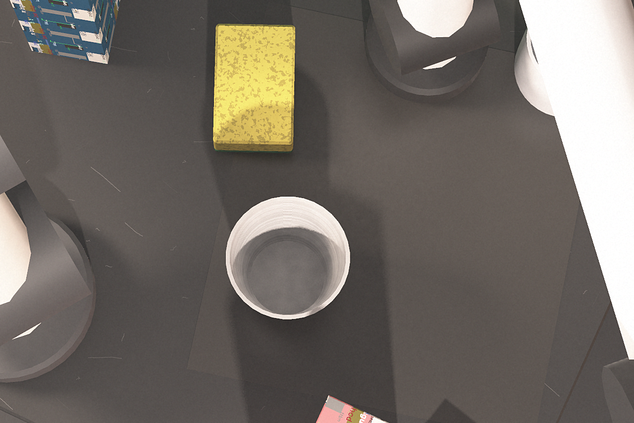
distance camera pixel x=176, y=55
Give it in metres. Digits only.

1.7

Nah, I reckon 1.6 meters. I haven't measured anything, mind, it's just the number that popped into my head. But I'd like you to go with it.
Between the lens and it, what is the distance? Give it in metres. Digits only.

1.7

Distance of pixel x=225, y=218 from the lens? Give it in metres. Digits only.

1.7

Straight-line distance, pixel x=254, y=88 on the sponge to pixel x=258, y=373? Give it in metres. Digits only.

0.2

